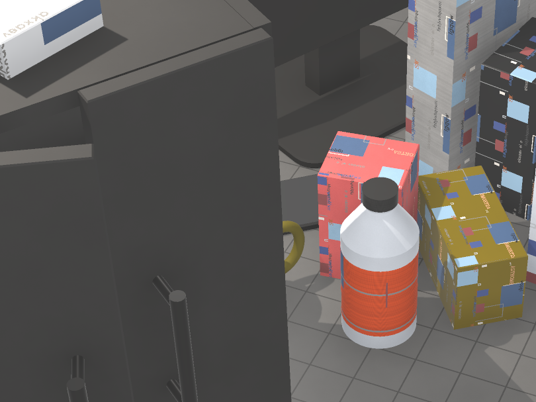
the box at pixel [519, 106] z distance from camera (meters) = 1.29
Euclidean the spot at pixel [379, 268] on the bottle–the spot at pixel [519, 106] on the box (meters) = 0.22
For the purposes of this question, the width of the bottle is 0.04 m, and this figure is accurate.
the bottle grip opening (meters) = 0.04
